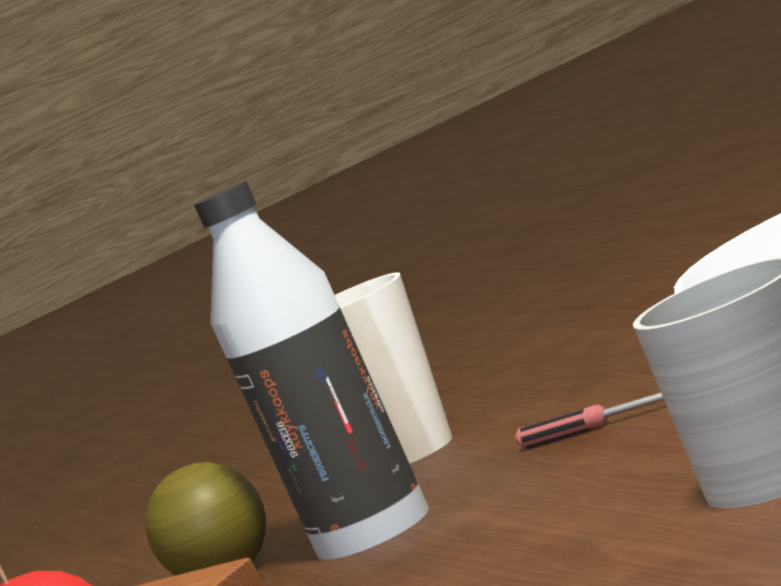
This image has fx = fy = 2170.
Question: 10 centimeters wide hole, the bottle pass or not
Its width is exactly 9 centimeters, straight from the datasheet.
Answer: yes

